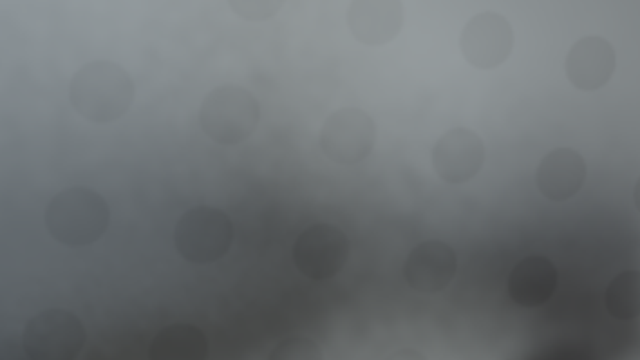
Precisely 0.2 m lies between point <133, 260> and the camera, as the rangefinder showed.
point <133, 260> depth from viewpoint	0.2 m
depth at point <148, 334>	0.2 m
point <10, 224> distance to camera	0.19 m
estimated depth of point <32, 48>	0.19 m
